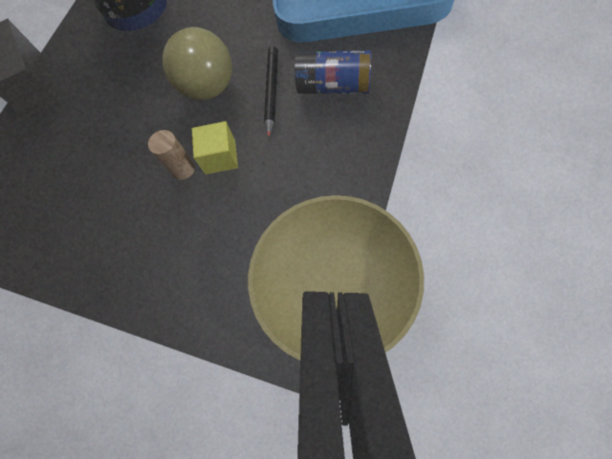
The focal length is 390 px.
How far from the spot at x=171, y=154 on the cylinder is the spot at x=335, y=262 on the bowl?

approx. 0.147 metres

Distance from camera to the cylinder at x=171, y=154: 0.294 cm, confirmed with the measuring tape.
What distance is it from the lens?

About 0.294 metres, going by the photo. Is 0.294 cm a typo?

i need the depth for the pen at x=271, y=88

approx. 0.339 metres

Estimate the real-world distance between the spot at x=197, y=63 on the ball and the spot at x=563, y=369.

approx. 0.336 metres

